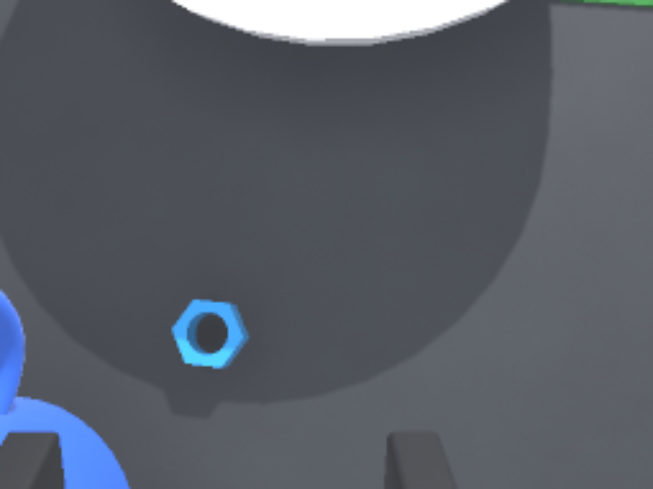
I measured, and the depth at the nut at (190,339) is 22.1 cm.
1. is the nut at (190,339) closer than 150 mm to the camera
no
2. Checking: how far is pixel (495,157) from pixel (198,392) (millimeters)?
125 mm
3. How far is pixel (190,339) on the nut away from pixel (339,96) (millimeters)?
96 mm
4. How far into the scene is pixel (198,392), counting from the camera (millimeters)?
225 mm
